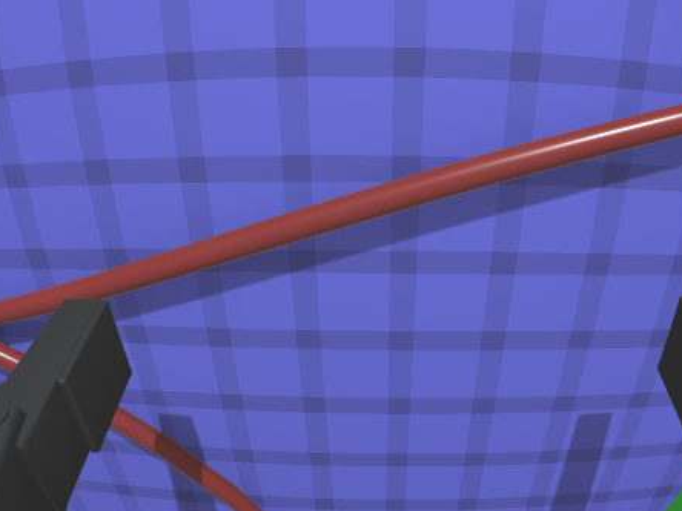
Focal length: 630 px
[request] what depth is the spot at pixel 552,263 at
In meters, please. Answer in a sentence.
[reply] The spot at pixel 552,263 is at a depth of 0.144 meters.
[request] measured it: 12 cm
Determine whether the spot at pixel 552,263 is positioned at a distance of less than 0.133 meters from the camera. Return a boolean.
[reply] True
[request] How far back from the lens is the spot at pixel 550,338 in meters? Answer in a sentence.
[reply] Seen from the camera, the spot at pixel 550,338 lies at a depth of 0.13 meters.
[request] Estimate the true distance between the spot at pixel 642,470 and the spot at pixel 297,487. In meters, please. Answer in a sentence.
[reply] A string stretched from the spot at pixel 642,470 to the spot at pixel 297,487 would measure 0.095 meters.
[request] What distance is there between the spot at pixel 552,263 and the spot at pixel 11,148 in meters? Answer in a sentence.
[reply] The Euclidean distance from the spot at pixel 552,263 to the spot at pixel 11,148 measures 0.111 meters.
